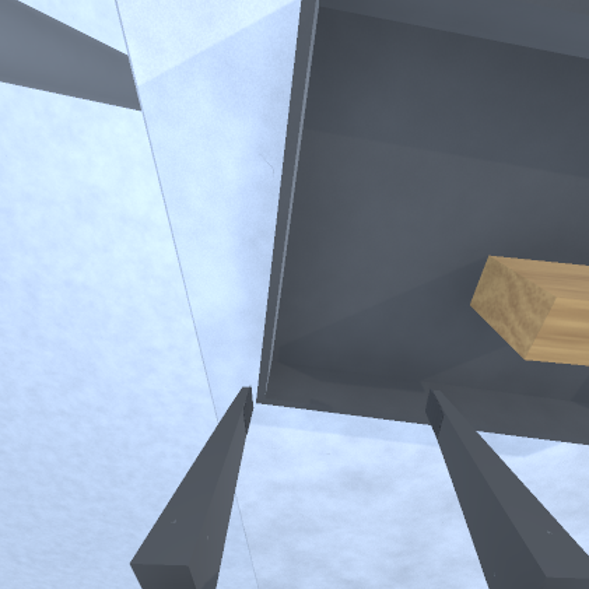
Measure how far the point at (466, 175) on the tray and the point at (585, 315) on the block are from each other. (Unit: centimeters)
Around 8.1 centimeters.
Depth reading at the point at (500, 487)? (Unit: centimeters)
Around 9.3 centimeters.
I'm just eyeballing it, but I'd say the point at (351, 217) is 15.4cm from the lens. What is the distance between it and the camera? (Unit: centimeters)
Around 15.5 centimeters.
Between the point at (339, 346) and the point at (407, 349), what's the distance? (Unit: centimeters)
Around 4.5 centimeters.
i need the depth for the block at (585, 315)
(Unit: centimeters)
Around 11.8 centimeters.
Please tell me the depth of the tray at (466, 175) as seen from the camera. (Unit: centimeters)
Around 14.2 centimeters.
